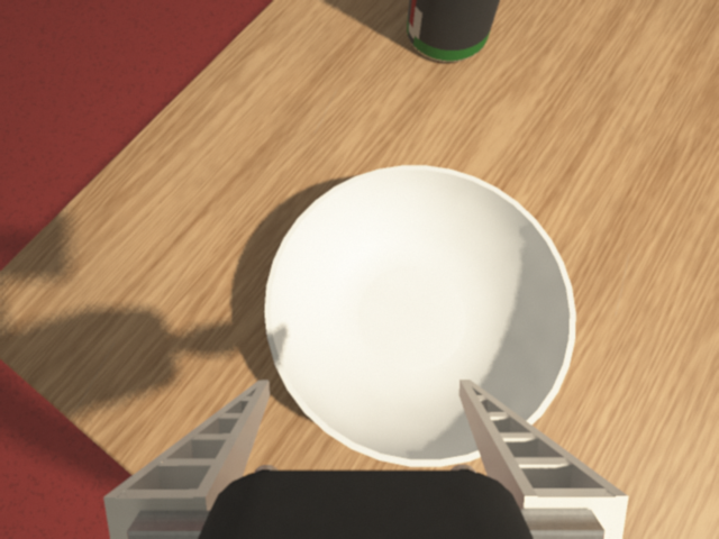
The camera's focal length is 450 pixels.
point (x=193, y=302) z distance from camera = 29 cm.
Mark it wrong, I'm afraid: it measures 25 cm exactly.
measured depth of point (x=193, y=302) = 25 cm.
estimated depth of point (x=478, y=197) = 23 cm.
